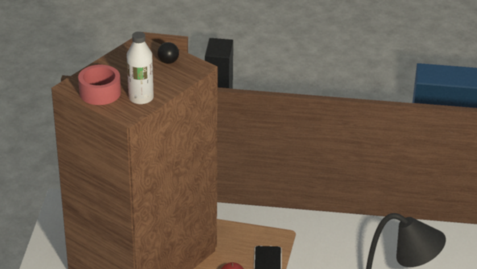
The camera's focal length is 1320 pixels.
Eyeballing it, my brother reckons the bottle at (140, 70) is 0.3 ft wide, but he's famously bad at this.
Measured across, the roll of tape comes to 0.3 ft.
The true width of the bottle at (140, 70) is 0.2 ft.
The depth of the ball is 10.5 ft.
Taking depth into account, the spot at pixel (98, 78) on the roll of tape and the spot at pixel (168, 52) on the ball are 0.6 ft apart.
